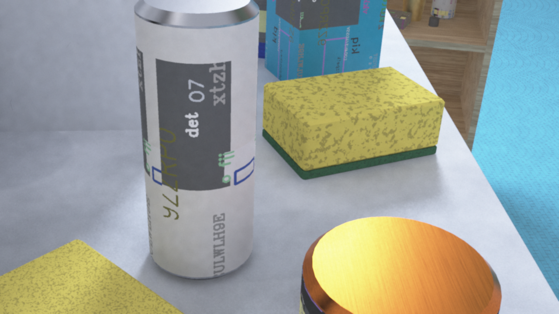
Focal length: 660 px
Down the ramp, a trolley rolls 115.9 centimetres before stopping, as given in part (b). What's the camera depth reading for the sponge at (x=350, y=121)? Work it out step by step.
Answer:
Physical span ≈ 12.2 cm
Endpoints: (262, 134), (443, 110)
Span in the image = √((443 − 262)² + (134 − 110)²) = 183 px
Depth = focal length × physical span ÷ span in the image = 660 × 12.2 ÷ 183 = 44.0 cm
